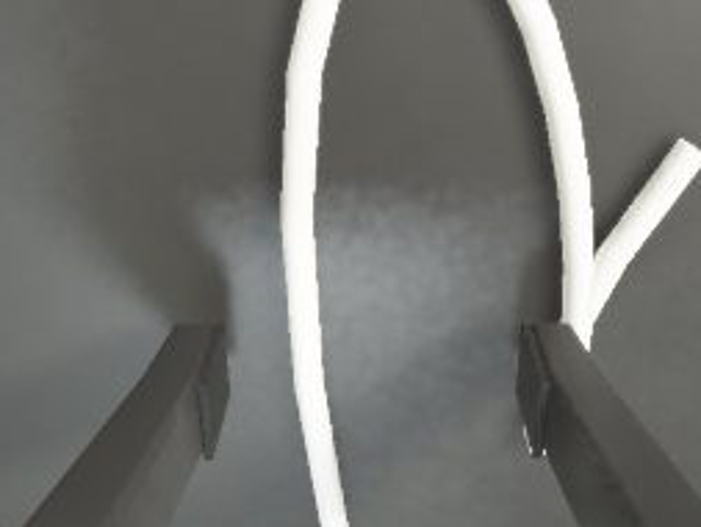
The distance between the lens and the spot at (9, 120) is 146 mm.
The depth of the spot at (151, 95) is 143 mm.
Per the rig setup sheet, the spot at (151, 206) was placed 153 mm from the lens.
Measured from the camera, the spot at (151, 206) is 153 mm away.
